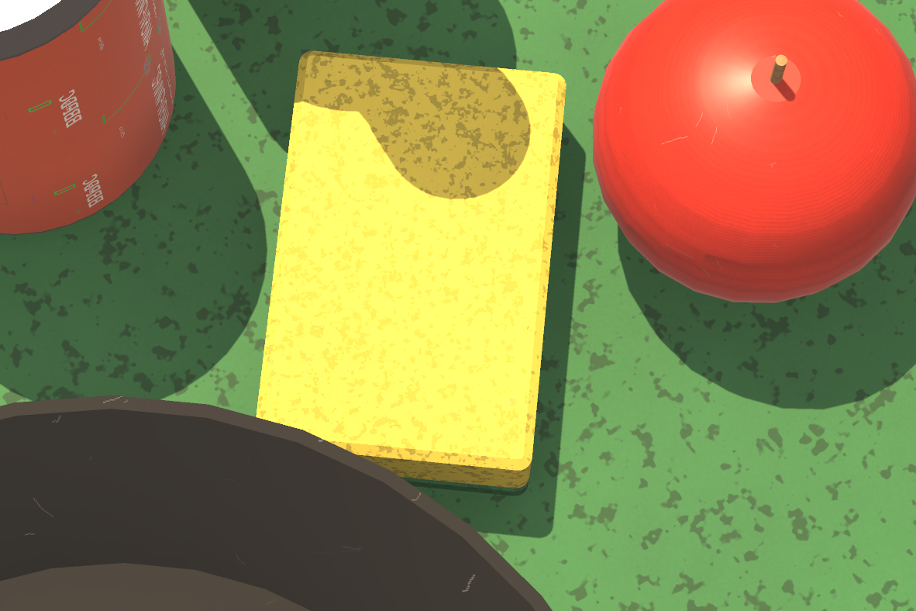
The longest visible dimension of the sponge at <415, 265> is 95 mm.
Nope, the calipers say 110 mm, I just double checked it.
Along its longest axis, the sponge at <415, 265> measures 110 mm.
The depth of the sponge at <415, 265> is 798 mm.
